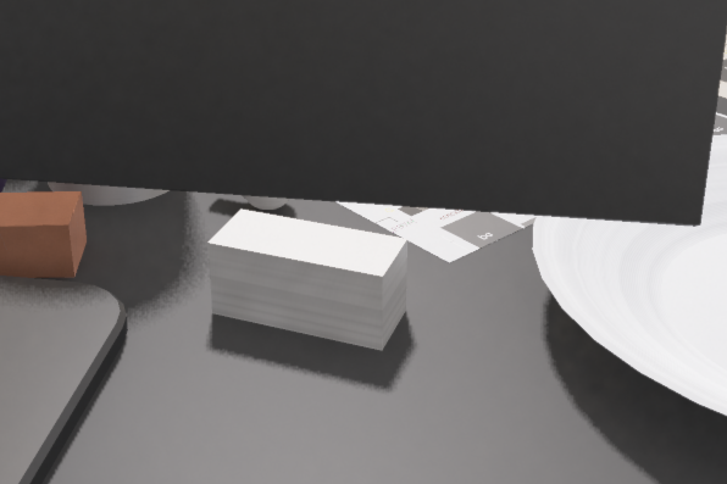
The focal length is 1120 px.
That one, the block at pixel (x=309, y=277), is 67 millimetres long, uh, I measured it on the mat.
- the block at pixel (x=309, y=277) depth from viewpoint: 366 millimetres
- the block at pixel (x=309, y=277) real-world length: 67 millimetres
